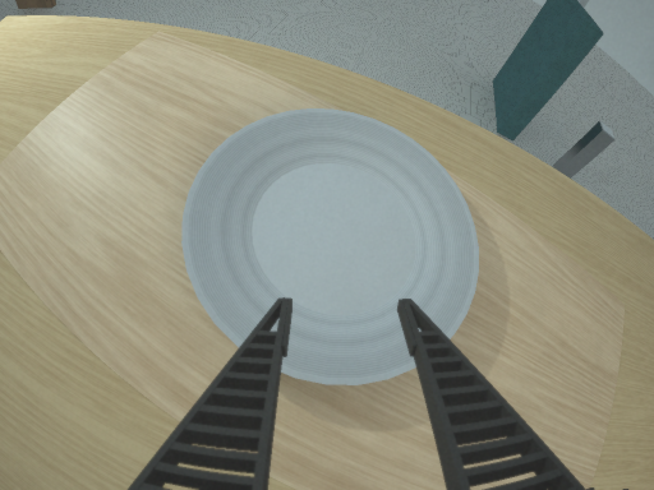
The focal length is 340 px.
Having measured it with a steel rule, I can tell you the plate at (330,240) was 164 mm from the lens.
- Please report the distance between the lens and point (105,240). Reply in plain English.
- Point (105,240) sits 144 mm from the camera.
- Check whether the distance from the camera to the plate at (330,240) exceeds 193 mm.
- no
